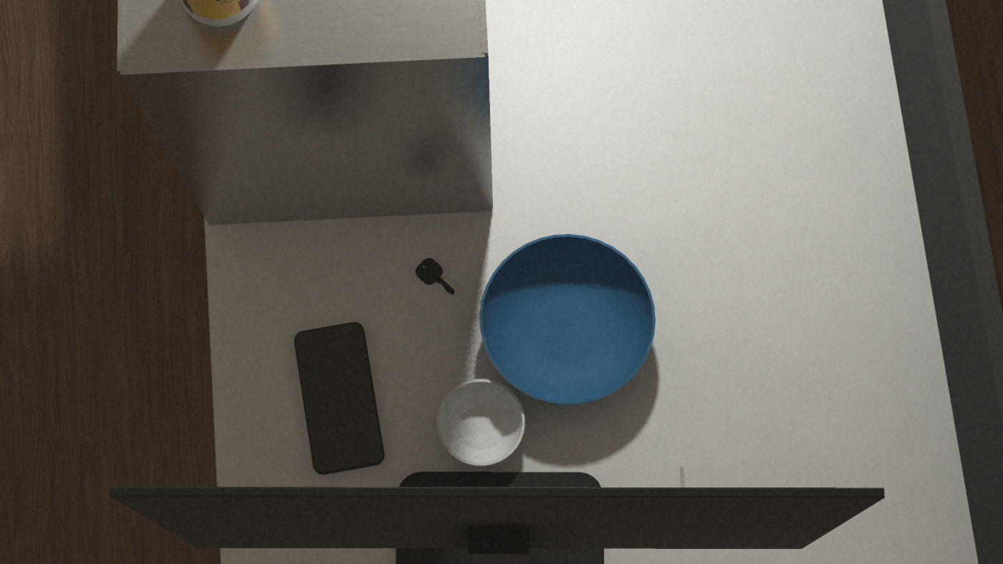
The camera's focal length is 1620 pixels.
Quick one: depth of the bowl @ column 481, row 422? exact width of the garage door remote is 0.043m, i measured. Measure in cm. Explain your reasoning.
True size ~ 9.4 cm
Edges: (437, 422), (524, 422)
Size in the image = 524 - 437 = 87 px
Distance = focal length * true size / size in the image = 1620 * 9.4 / 87 = 175.0 cm
